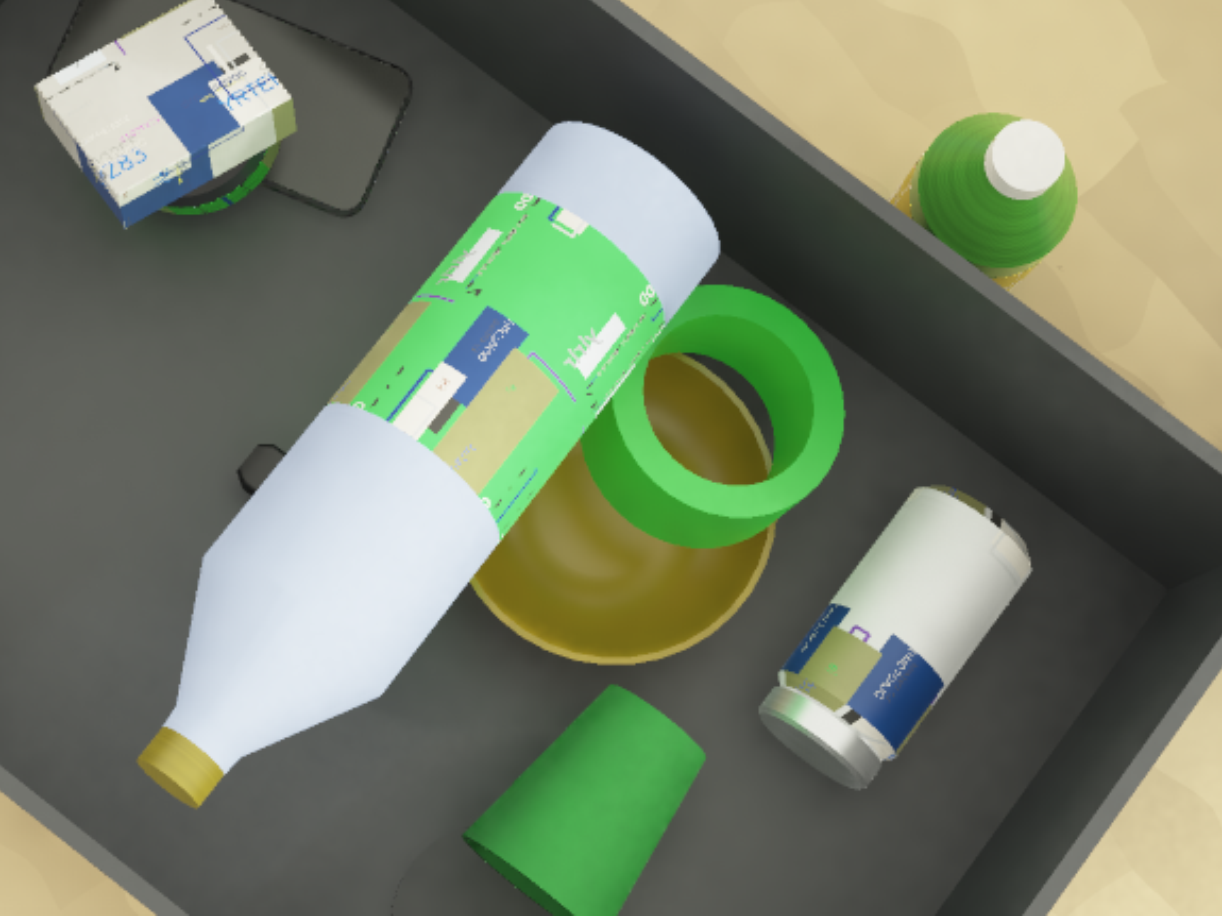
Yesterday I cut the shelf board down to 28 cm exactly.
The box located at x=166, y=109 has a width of 9 cm.
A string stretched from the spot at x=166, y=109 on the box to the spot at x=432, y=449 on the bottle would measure 21.6 cm.
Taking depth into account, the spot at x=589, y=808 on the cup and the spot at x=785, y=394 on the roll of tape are 20.1 cm apart.
